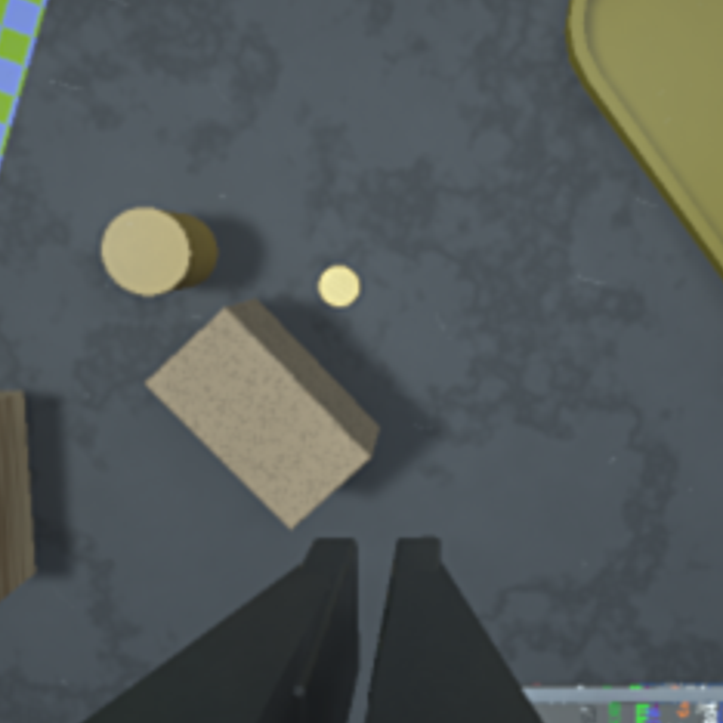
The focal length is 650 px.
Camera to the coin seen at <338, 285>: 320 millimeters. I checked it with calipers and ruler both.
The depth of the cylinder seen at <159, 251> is 291 millimeters.
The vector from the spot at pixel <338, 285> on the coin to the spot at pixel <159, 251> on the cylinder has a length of 81 millimeters.
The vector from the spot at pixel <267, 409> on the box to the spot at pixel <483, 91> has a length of 178 millimeters.
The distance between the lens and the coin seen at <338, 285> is 320 millimeters.
